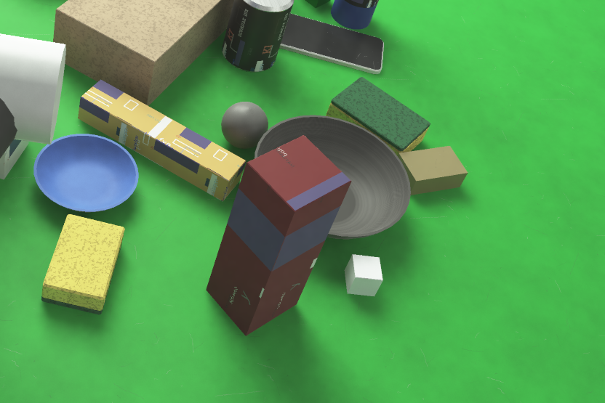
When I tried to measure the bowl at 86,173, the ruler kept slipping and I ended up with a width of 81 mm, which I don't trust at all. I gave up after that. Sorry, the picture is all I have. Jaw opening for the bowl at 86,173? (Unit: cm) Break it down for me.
Depth ≈ 101.9 cm
Endpoints: (34, 172), (137, 172)
Size in the image = 137 − 34 = 103 px
Focal length ≈ 930 px
Actual size = depth × size in the image / focal length = 101.9 × 103 / 930 = 11.3 cm
